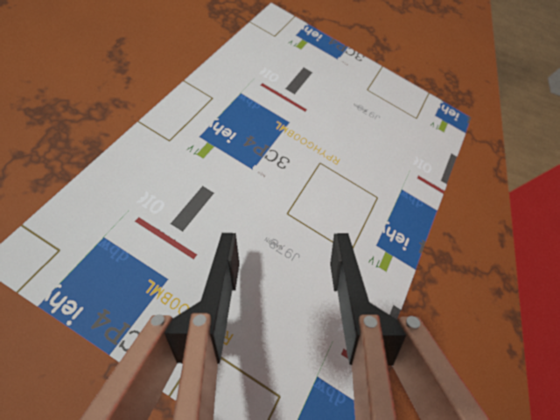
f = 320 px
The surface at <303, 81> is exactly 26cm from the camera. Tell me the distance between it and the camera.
26cm.
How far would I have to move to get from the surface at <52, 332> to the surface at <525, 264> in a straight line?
74cm.
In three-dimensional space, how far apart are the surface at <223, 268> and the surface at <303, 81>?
18cm.
